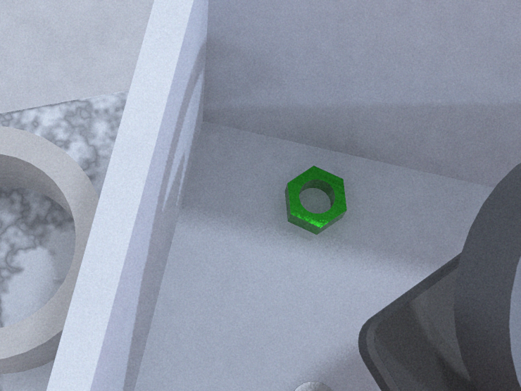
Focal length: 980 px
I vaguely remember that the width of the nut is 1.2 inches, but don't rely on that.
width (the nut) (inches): 1.1
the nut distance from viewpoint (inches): 17.9
